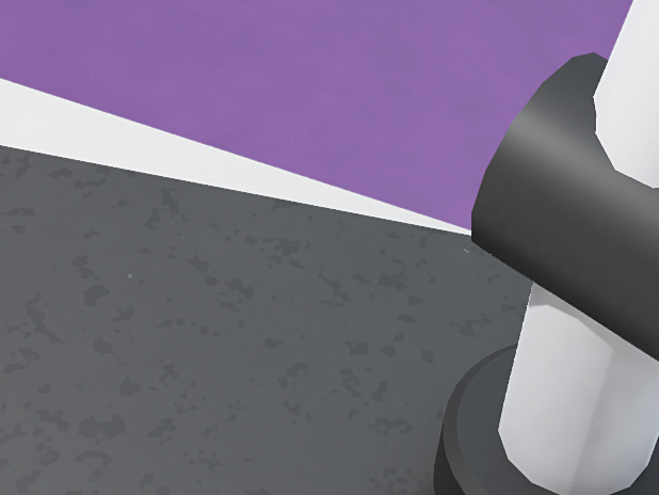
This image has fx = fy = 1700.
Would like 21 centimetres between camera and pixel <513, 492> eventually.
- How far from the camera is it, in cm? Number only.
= 53
